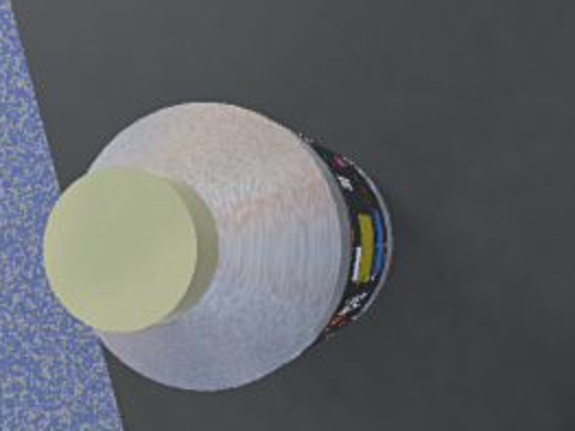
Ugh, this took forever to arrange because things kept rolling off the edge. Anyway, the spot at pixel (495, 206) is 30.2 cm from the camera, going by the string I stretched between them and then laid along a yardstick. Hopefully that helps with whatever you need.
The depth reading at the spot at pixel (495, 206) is 30.2 cm.
